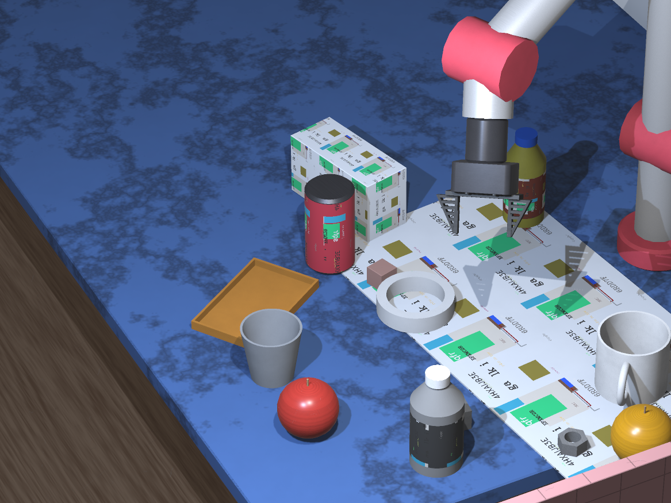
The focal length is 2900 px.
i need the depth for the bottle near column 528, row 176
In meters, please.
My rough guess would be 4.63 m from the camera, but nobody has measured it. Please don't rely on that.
3.86

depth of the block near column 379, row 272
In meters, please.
3.79

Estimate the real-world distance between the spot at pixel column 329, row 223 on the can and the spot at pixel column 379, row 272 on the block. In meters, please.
0.09

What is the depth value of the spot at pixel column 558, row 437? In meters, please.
3.54

